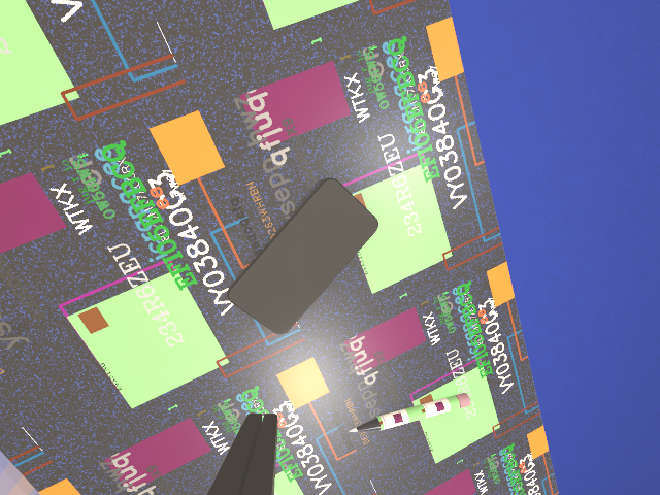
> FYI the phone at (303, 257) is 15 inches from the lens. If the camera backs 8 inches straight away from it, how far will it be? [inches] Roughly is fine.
23
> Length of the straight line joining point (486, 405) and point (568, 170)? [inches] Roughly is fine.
58
